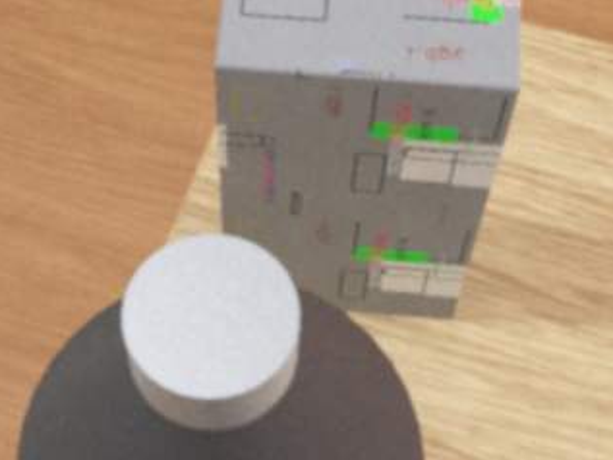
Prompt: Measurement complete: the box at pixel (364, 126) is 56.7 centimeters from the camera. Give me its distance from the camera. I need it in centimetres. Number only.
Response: 56.7

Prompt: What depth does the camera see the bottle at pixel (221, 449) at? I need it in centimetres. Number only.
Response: 32.6

